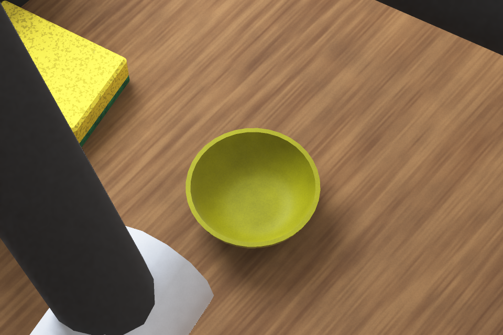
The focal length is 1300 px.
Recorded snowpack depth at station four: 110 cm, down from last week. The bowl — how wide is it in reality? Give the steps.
Distance ≈ 81.4 cm
Edges: (186, 188), (319, 188)
Apparent span = 319 - 186 = 133 px
Physical span = distance × apparent span / focal length = 81.4 × 133 / 1300 = 8.3 cm
